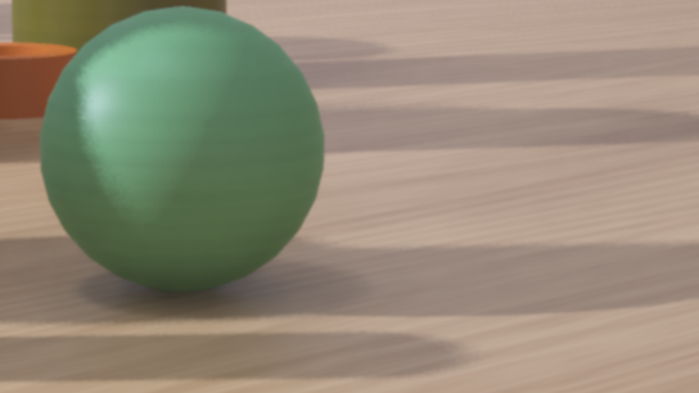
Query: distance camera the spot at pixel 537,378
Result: Depth: 0.369 m.
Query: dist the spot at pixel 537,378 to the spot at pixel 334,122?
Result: It's about 0.314 m.
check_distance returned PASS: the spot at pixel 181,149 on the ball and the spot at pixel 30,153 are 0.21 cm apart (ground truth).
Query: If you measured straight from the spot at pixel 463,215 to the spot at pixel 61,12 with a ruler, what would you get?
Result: About 0.255 m apart.
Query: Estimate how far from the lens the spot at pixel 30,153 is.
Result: It's about 0.608 m away.
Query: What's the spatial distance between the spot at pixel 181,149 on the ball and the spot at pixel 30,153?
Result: I think there's been a mix-up: it looks like 0.213 m, not 0.21 cm.
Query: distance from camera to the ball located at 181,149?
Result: 0.403 m or so.
